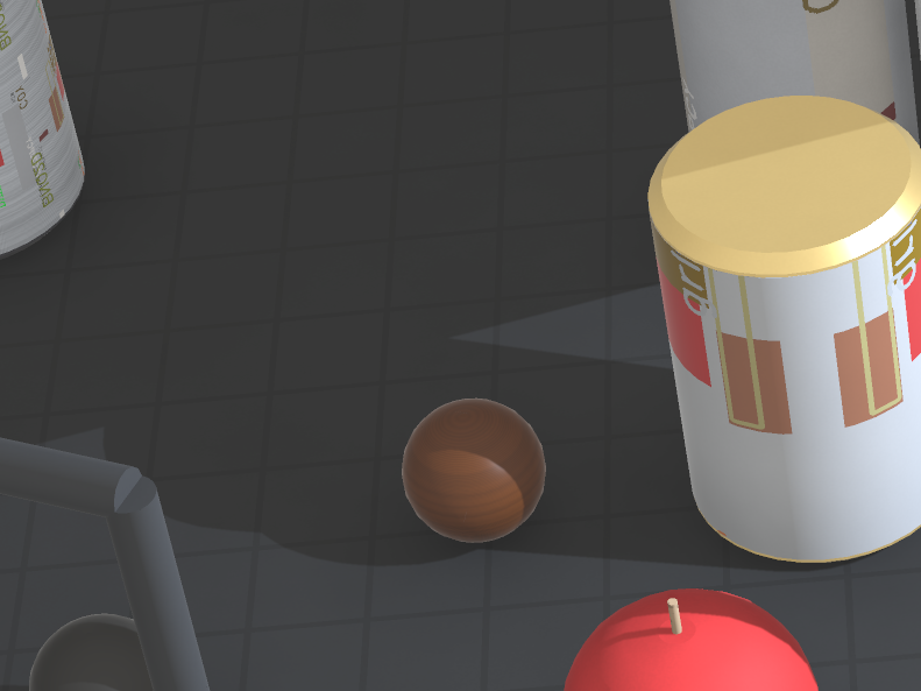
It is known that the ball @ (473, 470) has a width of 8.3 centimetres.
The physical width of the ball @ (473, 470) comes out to 8.3 centimetres.
